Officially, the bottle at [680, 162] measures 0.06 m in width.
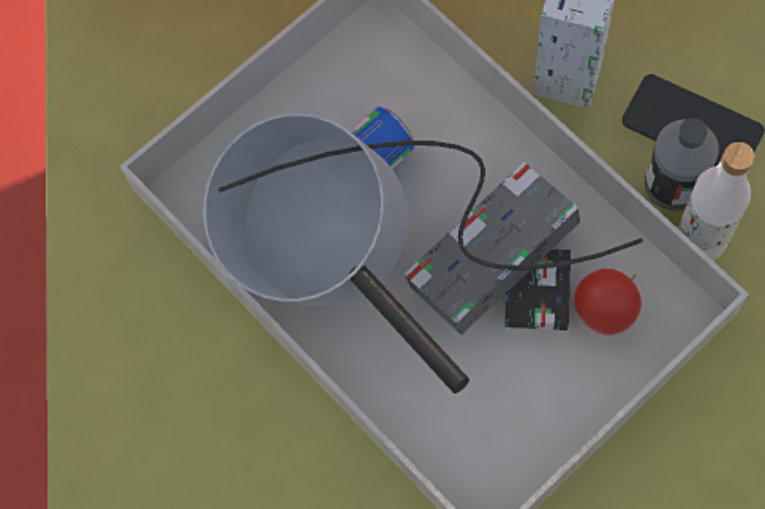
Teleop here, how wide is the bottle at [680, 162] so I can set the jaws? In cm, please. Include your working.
True span ≈ 6.0 cm (your figure)
Answer: 6.0 cm
